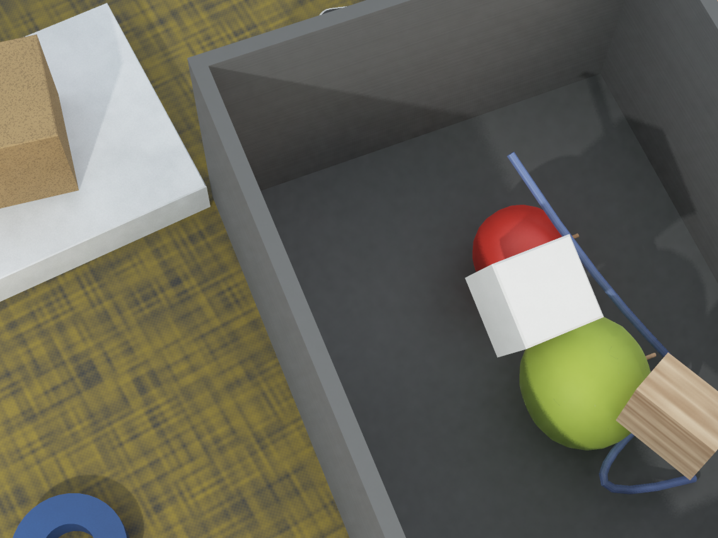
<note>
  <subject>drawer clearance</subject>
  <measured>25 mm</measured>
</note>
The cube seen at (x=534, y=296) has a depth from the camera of 722 mm.
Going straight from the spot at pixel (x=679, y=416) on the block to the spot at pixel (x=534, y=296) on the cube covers 101 mm.
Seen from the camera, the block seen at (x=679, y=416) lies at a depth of 710 mm.
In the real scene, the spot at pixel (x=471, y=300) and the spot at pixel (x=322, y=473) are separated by 152 mm, point to point.
